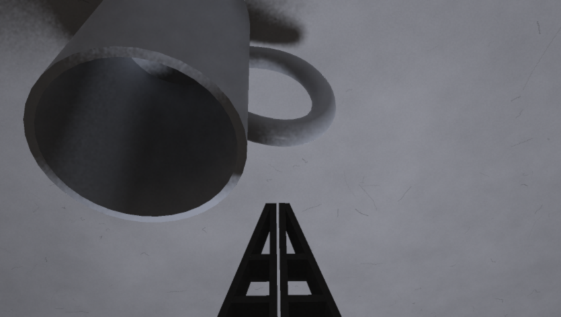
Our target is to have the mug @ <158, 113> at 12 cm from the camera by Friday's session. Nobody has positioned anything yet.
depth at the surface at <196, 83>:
23 cm
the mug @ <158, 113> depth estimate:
21 cm
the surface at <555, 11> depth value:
22 cm
